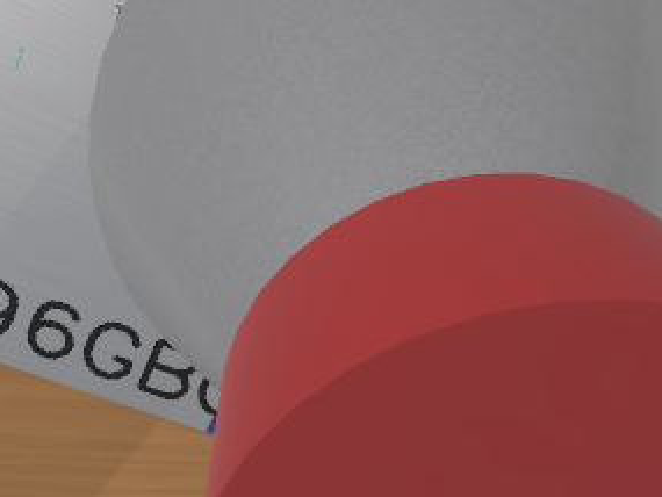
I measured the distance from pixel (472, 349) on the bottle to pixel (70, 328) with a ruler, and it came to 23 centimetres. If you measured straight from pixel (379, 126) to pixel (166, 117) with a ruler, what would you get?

2 centimetres

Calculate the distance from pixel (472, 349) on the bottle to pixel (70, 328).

23 centimetres

